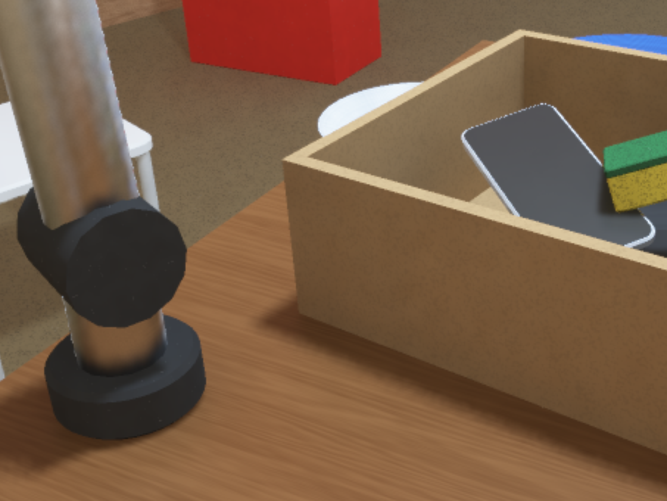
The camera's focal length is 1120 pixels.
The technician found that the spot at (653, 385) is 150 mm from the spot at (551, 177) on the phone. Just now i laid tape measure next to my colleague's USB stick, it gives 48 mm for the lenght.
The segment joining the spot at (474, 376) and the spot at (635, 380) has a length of 97 mm.
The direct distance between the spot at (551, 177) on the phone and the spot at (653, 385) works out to 150 mm.
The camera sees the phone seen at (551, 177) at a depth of 623 mm.
